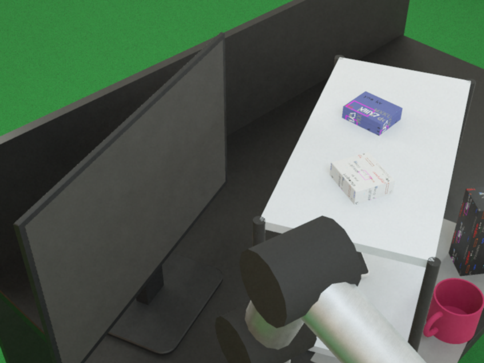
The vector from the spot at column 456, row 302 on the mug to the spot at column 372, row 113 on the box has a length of 38 cm.
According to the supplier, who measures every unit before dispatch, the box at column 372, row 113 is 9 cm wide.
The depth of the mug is 133 cm.
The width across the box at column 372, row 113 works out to 9 cm.
